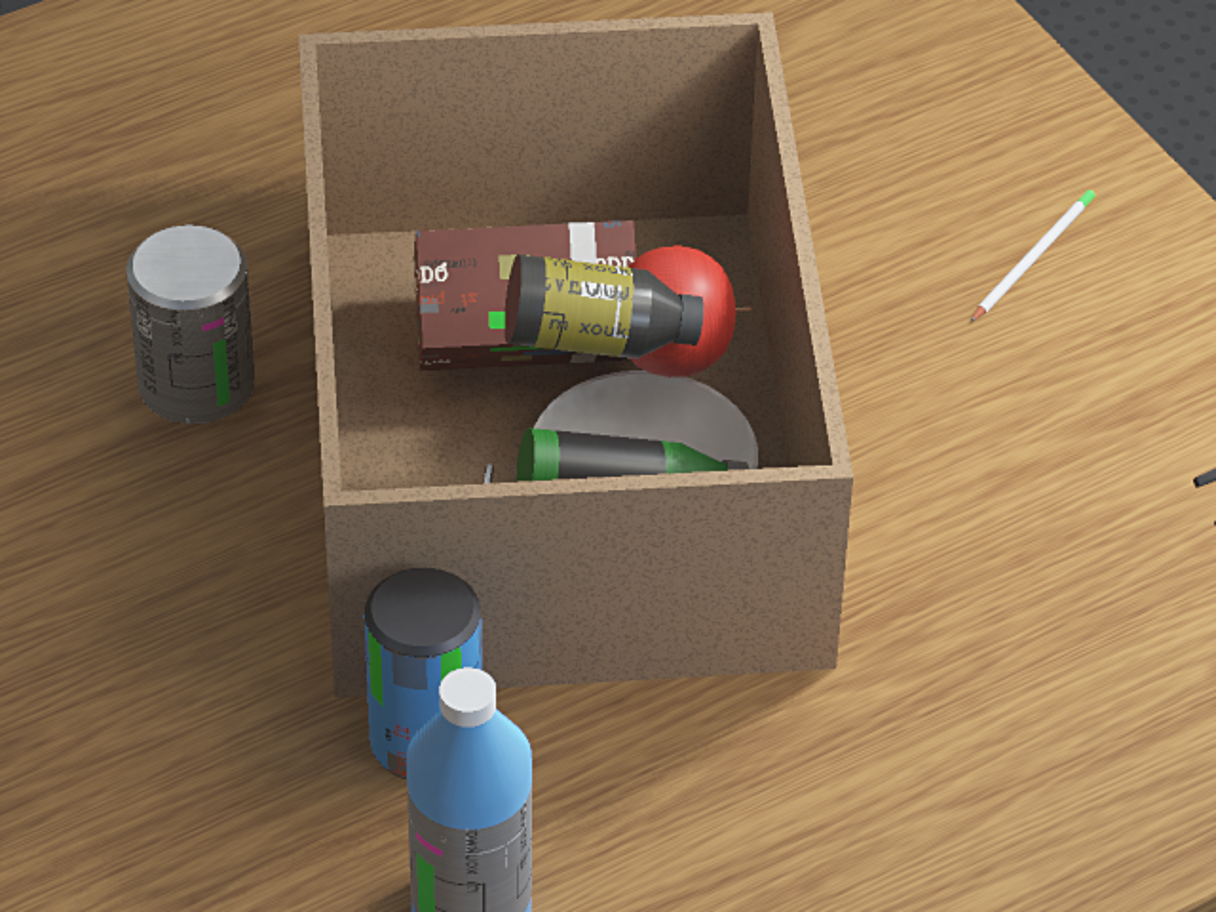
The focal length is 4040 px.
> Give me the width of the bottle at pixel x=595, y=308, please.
5 cm
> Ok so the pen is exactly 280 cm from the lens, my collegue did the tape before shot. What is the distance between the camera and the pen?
280 cm
